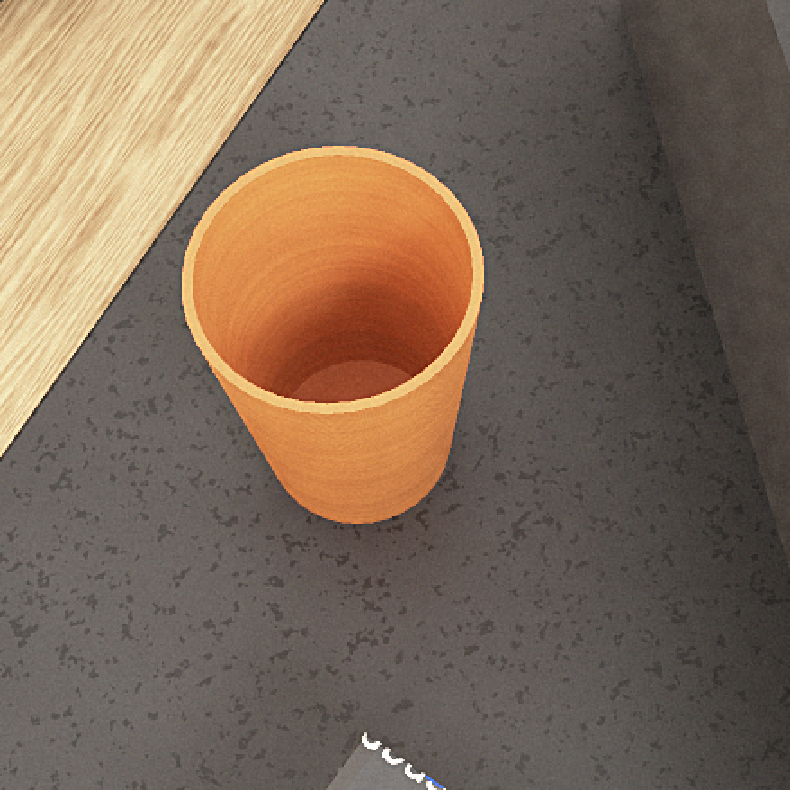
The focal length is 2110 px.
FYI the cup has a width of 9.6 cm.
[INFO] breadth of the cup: 9.6 cm
